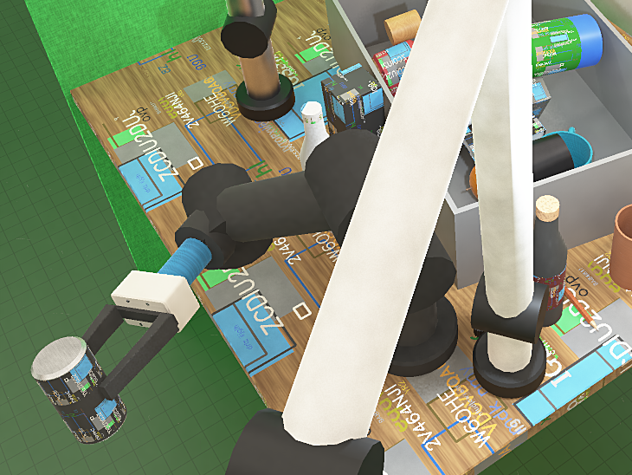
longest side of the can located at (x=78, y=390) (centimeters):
13.3
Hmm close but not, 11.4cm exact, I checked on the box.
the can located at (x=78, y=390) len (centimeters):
11.4
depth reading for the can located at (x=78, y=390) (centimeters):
94.1
